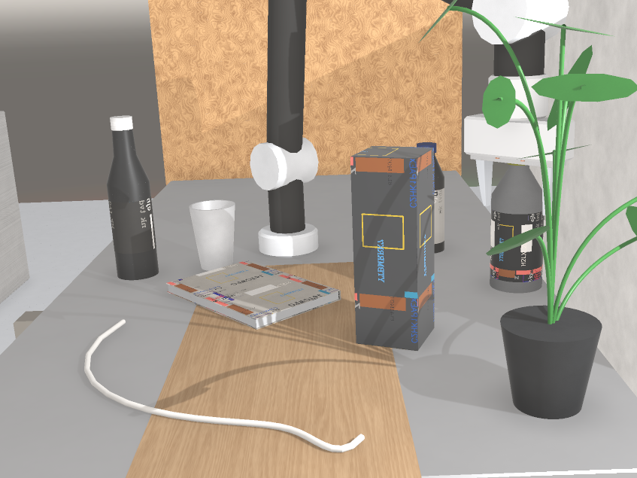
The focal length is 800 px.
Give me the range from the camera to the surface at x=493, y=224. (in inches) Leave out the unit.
40.8

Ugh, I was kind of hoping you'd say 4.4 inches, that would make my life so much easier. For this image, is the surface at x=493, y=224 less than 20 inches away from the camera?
no

